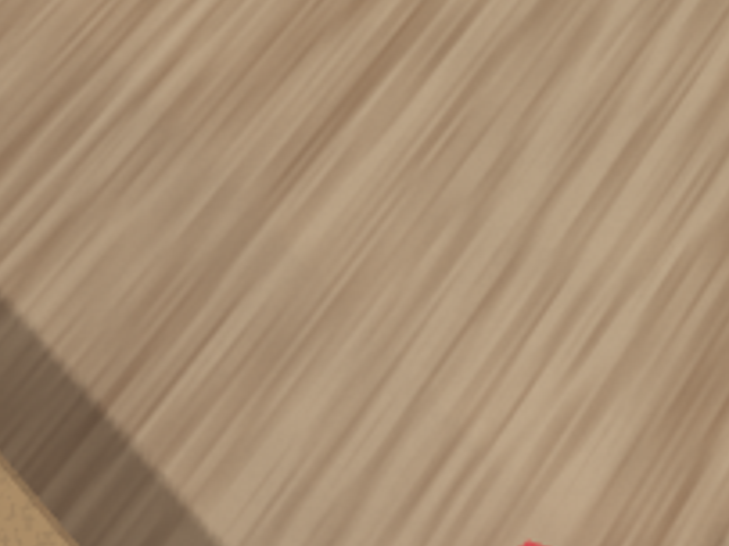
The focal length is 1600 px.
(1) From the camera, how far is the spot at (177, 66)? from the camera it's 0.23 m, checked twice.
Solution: 0.23 m
